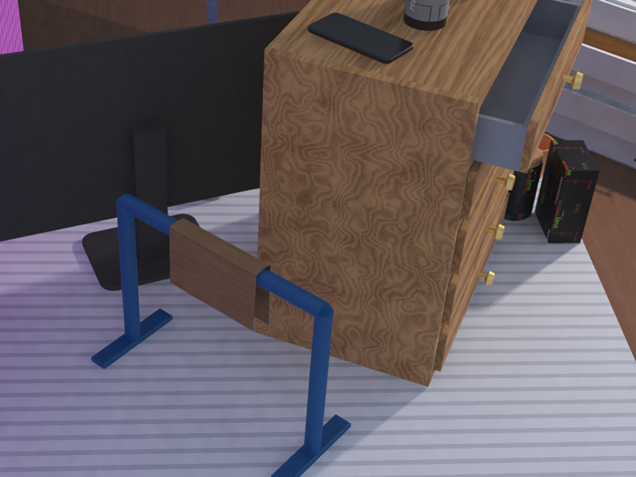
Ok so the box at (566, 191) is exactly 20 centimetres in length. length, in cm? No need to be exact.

20 centimetres

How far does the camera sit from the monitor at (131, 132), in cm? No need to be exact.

178 centimetres

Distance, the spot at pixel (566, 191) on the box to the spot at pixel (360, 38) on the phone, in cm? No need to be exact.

65 centimetres

